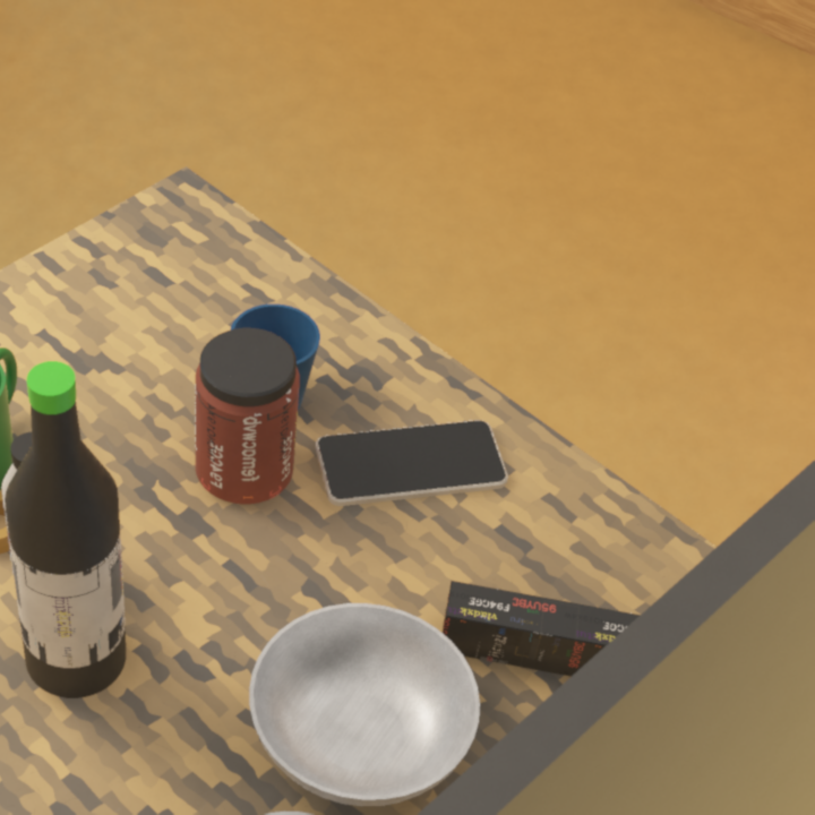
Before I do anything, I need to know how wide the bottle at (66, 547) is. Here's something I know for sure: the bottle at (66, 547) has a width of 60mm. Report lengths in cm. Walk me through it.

Physical size ≈ 6.0 cm (given)
There's nothing to calculate: the width is 6.0 cm.
